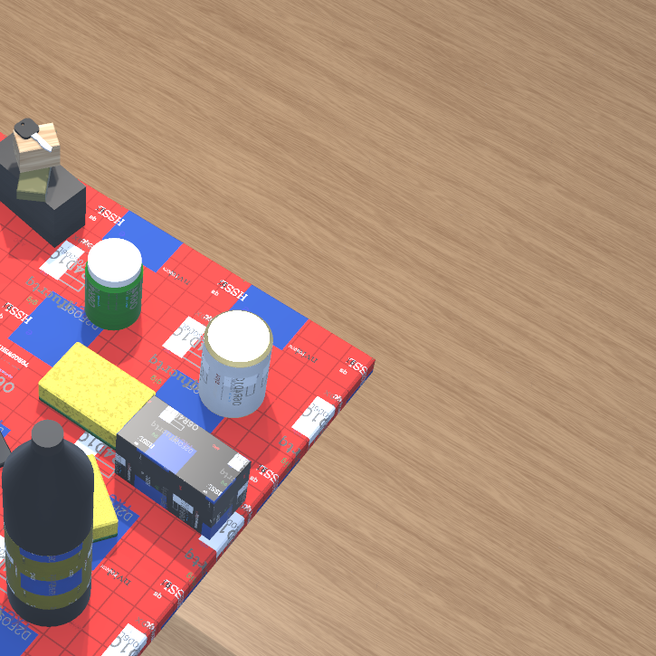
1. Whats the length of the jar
0.11 meters.
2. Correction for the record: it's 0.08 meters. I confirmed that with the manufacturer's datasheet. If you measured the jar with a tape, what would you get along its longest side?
0.08 meters.
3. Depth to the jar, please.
1.68 meters.
